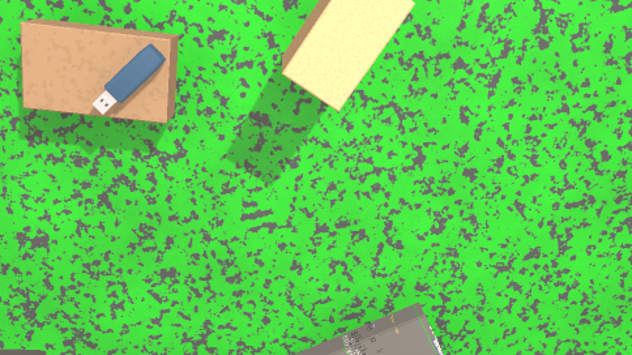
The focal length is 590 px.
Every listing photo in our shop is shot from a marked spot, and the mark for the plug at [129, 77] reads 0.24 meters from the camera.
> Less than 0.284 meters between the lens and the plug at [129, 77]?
Yes.
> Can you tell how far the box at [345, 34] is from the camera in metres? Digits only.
0.217
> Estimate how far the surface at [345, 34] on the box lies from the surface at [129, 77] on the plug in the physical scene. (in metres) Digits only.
0.09
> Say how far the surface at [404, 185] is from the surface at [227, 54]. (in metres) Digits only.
0.105
